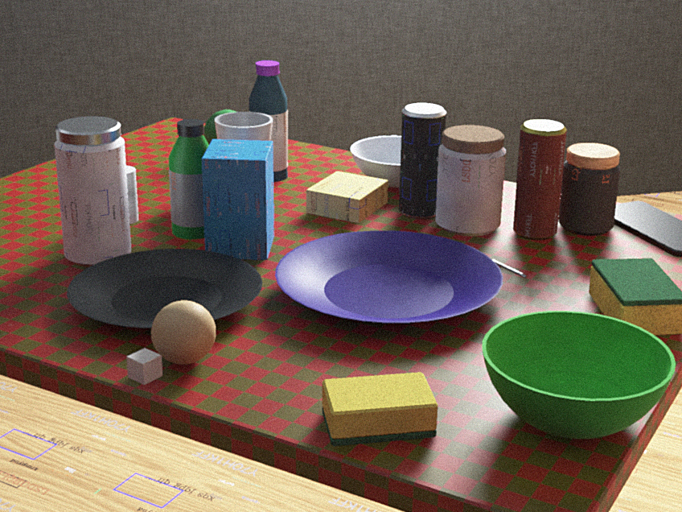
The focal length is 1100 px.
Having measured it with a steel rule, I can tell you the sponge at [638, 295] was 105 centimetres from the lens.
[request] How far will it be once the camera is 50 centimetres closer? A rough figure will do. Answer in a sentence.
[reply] That comes to 55 centimetres.
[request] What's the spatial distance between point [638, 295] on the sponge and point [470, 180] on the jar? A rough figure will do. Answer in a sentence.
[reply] It comes to 28 centimetres.
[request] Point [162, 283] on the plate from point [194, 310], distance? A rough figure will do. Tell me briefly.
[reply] Straight line: 18 centimetres.
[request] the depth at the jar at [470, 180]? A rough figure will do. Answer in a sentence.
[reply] The camera is 126 centimetres from the jar at [470, 180].
